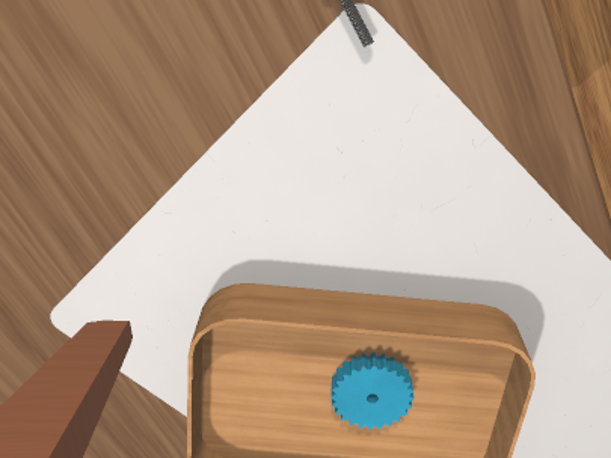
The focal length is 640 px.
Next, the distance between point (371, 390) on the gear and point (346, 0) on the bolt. approx. 8.9 inches
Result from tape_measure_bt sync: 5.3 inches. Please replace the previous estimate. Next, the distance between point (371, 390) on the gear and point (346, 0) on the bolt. 5.3 inches
